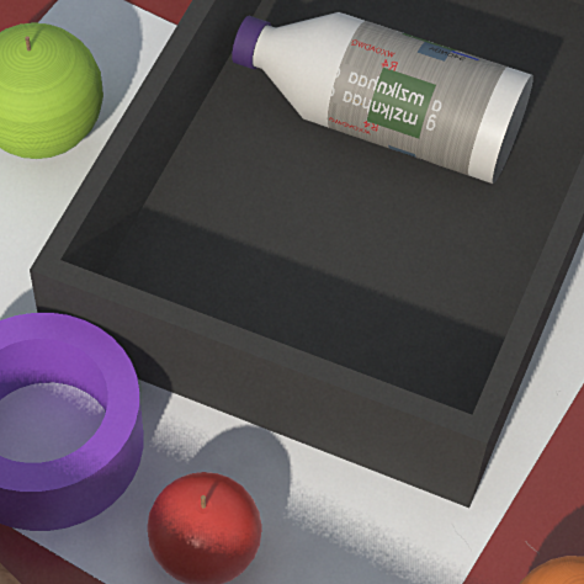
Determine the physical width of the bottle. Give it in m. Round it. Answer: 0.07
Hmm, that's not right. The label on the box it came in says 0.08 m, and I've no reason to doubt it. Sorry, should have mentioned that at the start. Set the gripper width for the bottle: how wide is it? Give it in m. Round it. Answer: 0.08
